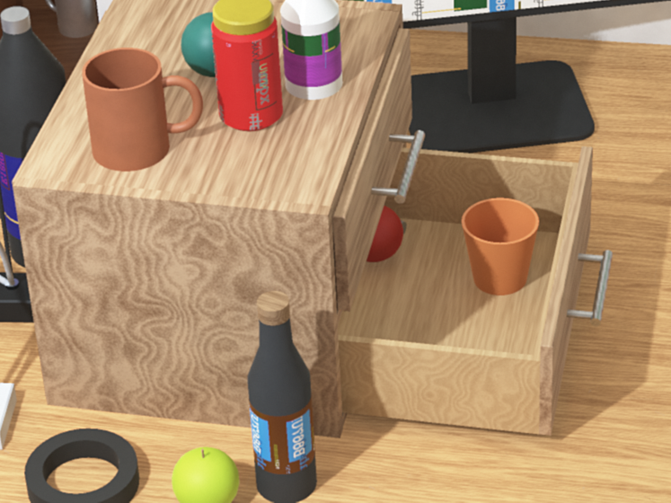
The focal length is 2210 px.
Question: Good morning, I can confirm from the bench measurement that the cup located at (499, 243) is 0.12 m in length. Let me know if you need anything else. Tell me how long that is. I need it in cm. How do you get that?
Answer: Actual span = 12.0 cm (as stated)
So the length is 12.0 cm.
